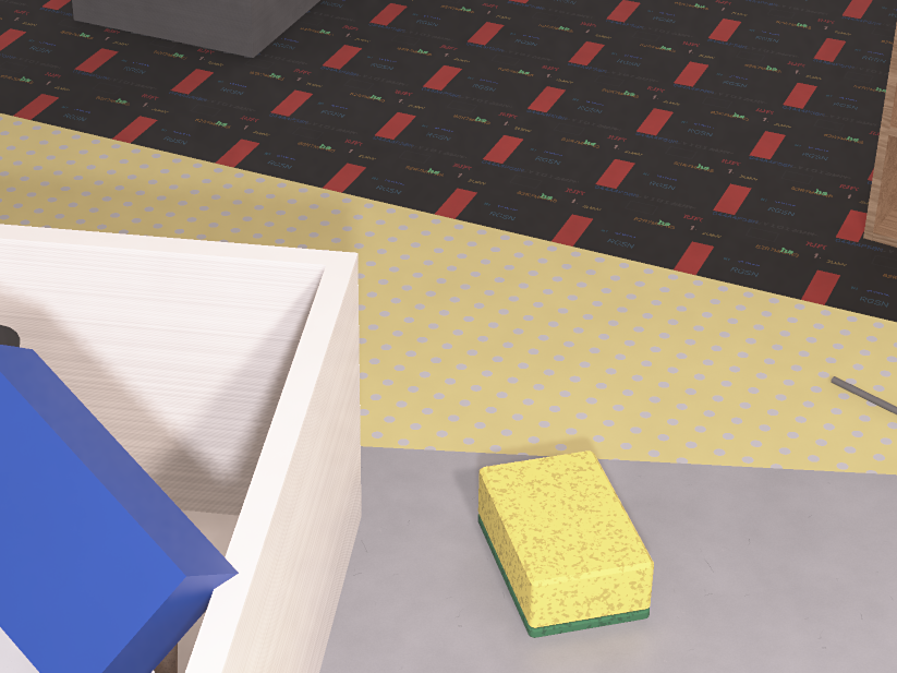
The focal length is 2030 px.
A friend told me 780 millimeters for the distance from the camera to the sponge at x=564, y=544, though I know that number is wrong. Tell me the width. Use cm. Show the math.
Depth ~ 106.1 cm
Opposite edges: (501, 571), (627, 514)
Size in the image = sqrt((627 - 501)**2 + (571 - 514)**2) = 138 px
Real size = depth * size in the image / focal length = 106.1 * 138 / 2030 = 7.2 cm
